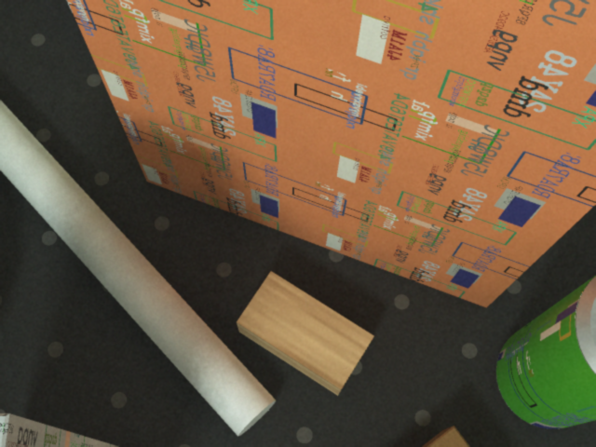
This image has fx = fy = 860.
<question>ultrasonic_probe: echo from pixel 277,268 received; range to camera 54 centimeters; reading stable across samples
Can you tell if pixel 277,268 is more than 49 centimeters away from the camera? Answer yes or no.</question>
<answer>yes</answer>
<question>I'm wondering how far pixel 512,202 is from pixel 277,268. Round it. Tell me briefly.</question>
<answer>From pixel 277,268 to pixel 512,202 it is 20 centimeters.</answer>
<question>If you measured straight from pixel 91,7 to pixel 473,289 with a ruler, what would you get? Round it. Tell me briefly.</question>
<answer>The segment joining pixel 91,7 and pixel 473,289 has a length of 28 centimeters.</answer>
